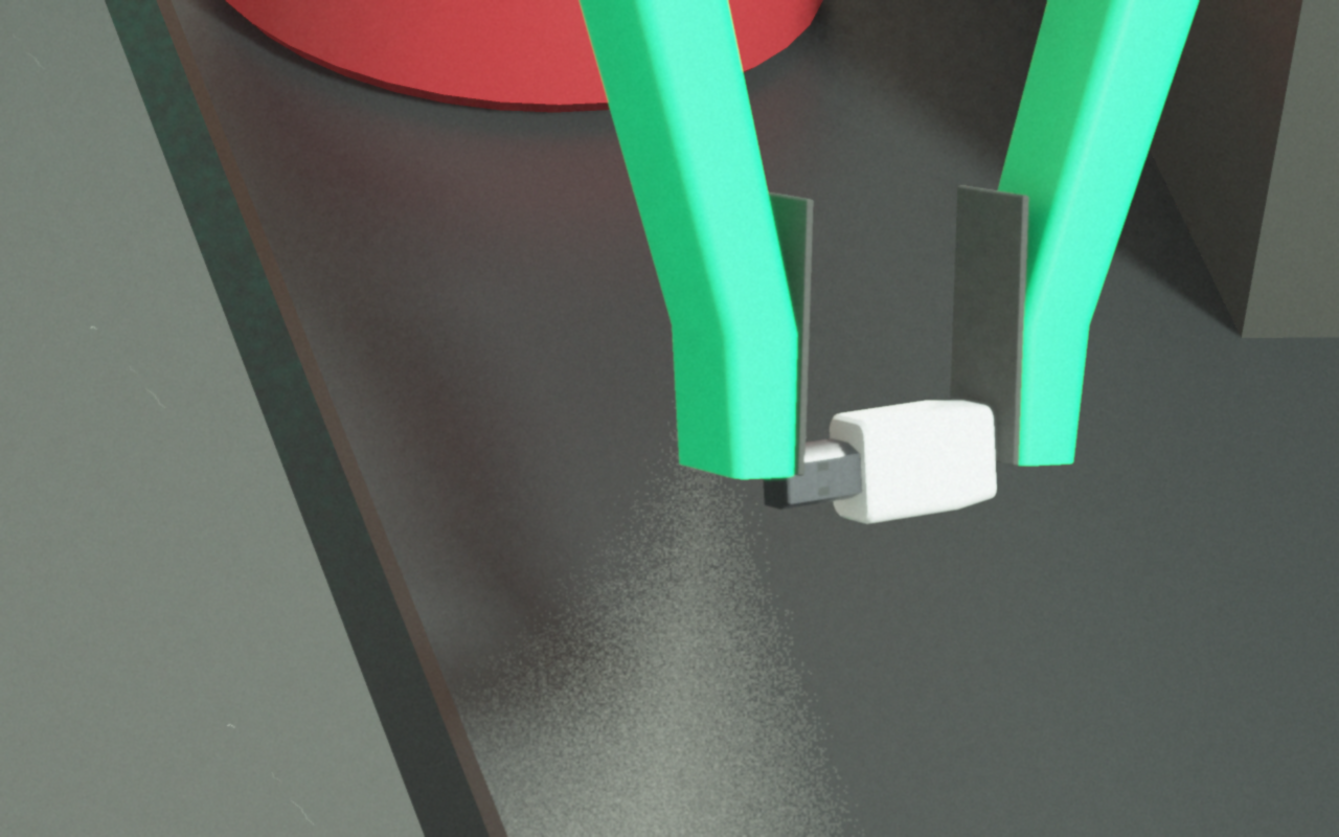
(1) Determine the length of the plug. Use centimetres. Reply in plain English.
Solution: Somewhere around 3.4 cm.
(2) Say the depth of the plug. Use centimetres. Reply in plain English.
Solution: I'd say 76.3 cm.
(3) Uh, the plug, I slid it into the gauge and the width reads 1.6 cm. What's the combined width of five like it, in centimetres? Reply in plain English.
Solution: Going by the figure you gave, it's 8 cm.
